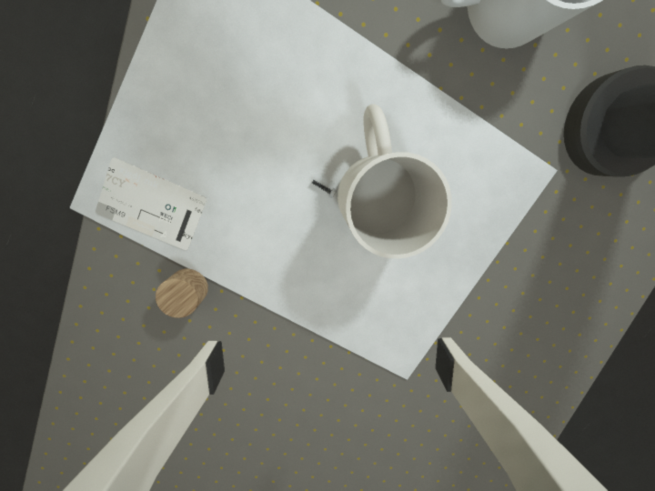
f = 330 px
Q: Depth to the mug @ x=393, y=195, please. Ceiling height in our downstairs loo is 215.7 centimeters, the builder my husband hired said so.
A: approximately 30.4 centimeters
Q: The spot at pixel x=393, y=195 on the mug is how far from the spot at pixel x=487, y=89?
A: approximately 12.2 centimeters
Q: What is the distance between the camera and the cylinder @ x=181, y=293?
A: approximately 29 centimeters
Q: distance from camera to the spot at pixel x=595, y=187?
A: approximately 31.7 centimeters
